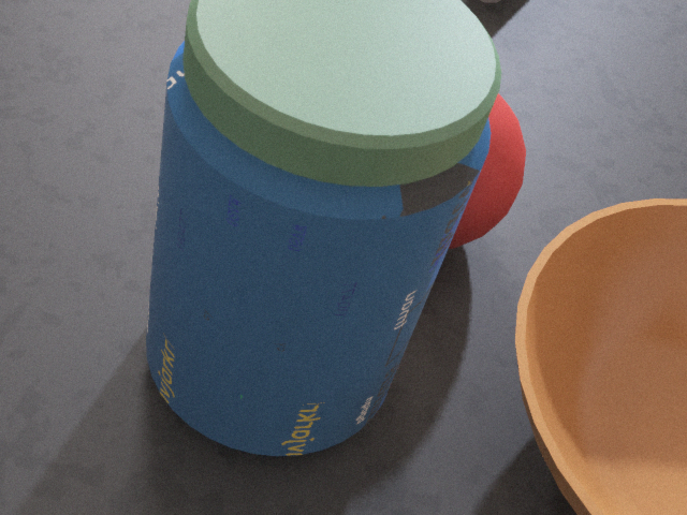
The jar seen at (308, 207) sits 210 millimetres from the camera.
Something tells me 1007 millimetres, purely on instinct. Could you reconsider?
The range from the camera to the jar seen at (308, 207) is 210 millimetres.
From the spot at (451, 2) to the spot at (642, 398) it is 163 millimetres.
